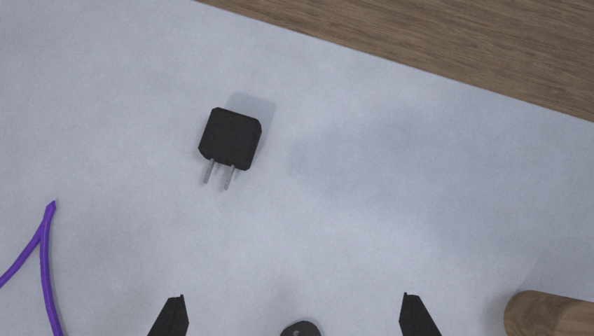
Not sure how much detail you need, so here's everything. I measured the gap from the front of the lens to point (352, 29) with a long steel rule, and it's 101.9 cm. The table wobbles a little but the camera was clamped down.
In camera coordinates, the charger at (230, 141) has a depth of 17.5 cm.
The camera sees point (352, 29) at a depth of 101.9 cm.
